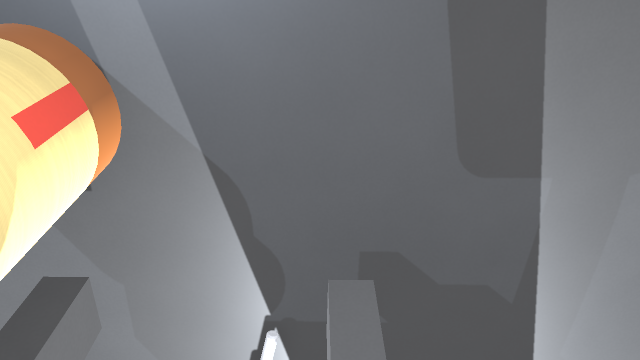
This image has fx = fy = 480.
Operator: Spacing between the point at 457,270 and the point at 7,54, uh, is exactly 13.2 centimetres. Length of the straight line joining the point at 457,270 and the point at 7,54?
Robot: I get 13.2 centimetres.
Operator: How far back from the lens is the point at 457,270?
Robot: The depth is 15.2 centimetres.
